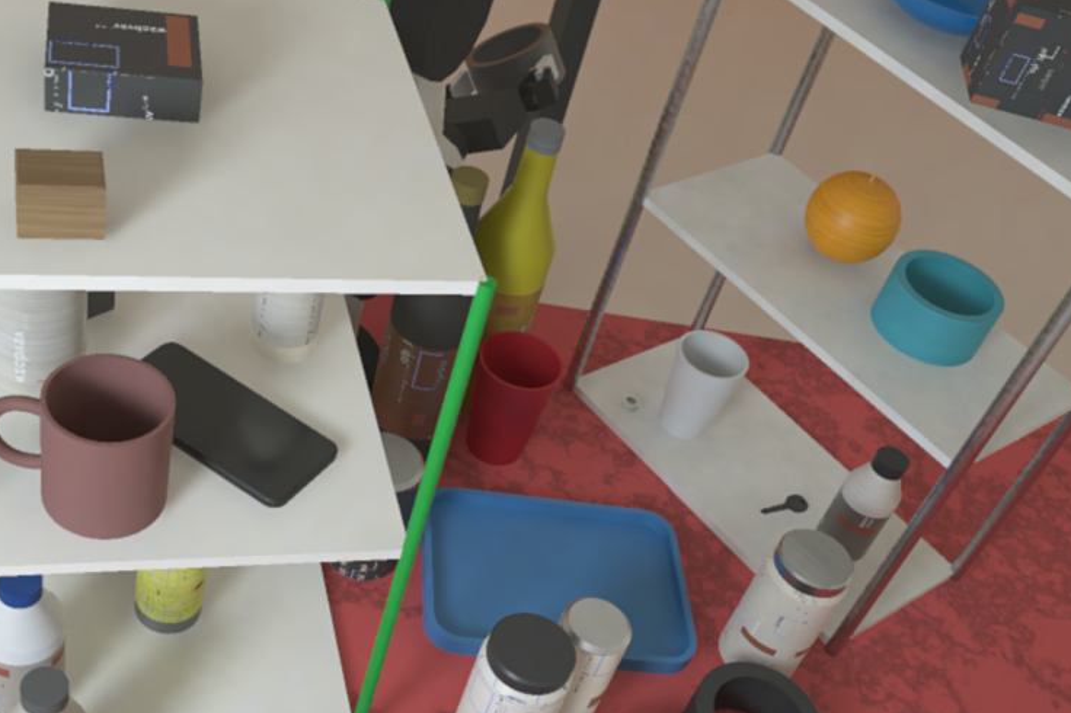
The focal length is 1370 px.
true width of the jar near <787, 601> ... 6.6cm.
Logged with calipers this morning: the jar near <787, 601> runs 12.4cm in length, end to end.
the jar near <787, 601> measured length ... 12.4cm.
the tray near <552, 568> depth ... 121.8cm.
